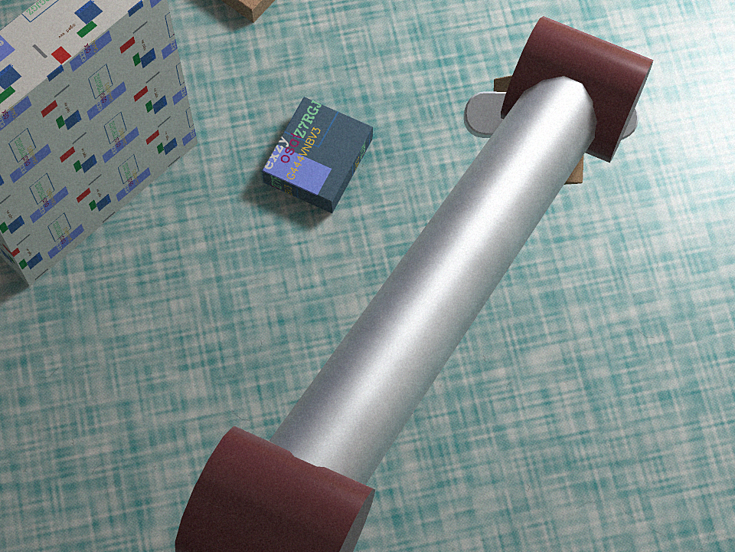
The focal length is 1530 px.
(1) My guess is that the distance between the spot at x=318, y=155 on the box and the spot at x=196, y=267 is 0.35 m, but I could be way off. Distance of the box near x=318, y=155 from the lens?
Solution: Approximately 1.38 m.
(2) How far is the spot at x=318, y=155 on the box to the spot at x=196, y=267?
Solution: That's roughly 0.15 m.
